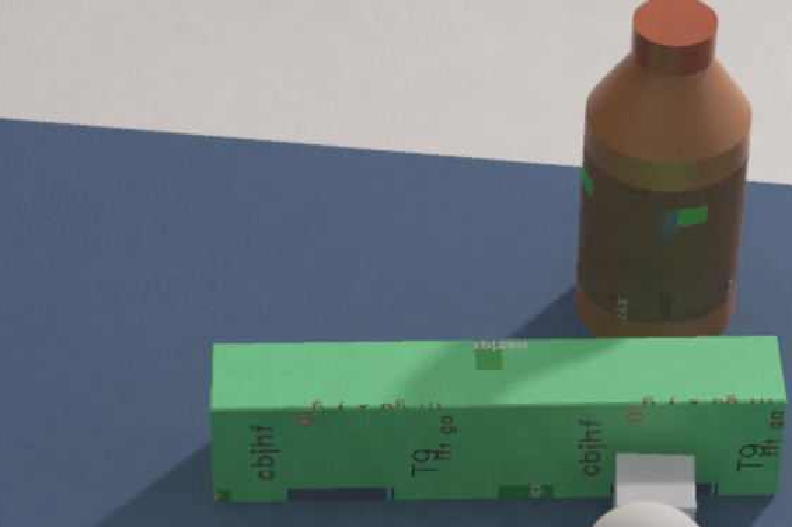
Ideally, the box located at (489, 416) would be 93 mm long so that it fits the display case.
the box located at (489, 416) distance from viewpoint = 1171 mm
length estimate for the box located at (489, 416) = 197 mm
